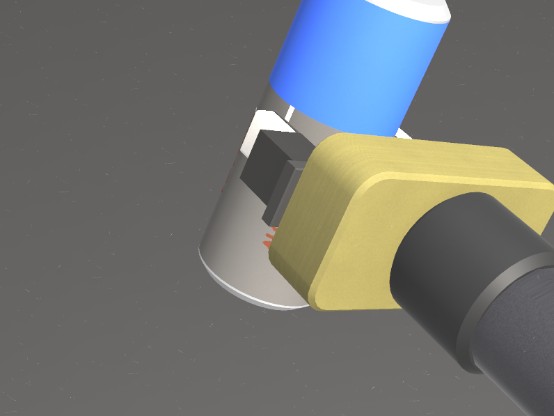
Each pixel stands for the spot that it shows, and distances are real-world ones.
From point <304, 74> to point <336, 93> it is 1.4 cm.
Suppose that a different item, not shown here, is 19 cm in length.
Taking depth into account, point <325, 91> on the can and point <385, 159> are 5.4 cm apart.
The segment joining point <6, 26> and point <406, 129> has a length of 62.9 cm.
